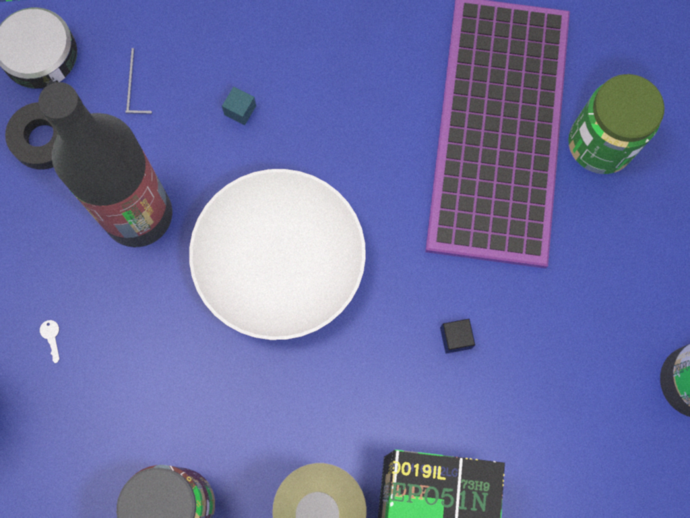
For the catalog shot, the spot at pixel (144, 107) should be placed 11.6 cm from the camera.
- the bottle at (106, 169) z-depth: 80 cm.
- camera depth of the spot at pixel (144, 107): 103.7 cm.
